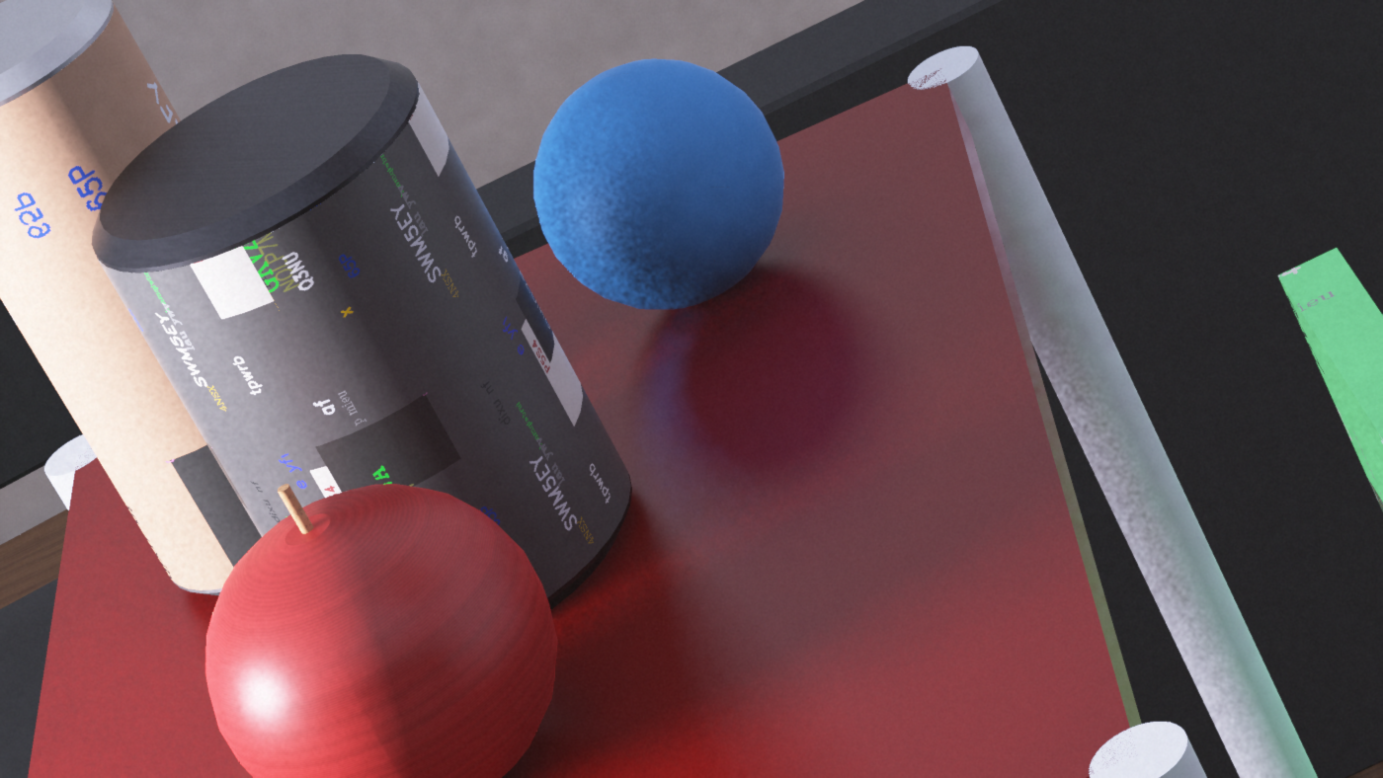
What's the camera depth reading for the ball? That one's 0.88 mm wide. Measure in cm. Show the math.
0.88 mm can't be right, so I'll go by the picture.
Physical span ≈ 5.6 cm
Endpoints: (547, 240), (769, 129)
Apparent span = sqrt((769 - 547)^2 + (240 - 129)^2) = 248 px
Focal length ≈ 4250 px
Depth = focal length * physical span / apparent span = 4250 * 5.6 / 248 = 96.0 cm
